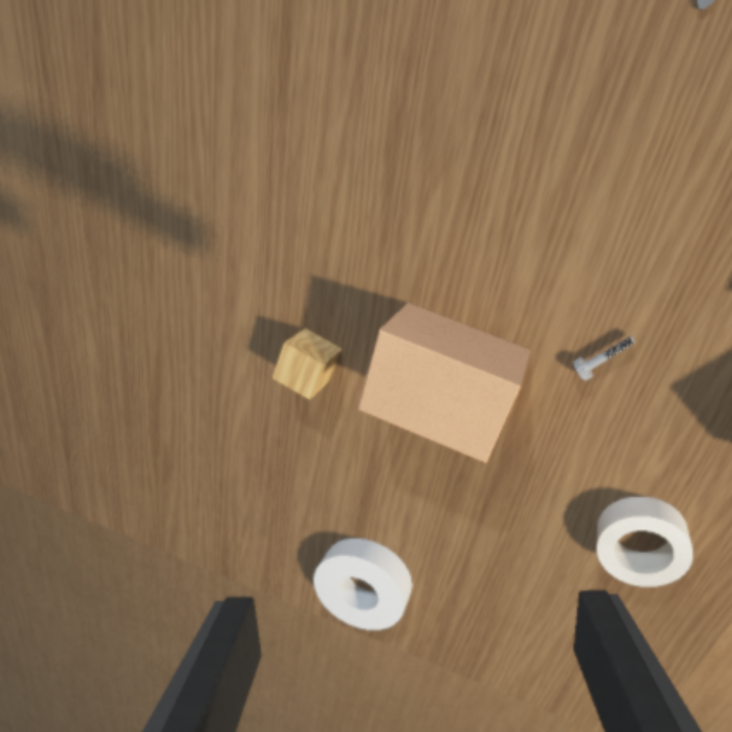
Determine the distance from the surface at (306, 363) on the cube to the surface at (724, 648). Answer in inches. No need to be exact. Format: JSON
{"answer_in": 64}
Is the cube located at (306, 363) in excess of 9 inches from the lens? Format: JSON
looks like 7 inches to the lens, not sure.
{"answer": true}
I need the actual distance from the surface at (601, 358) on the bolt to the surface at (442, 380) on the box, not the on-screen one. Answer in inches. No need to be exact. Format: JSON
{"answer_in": 3}
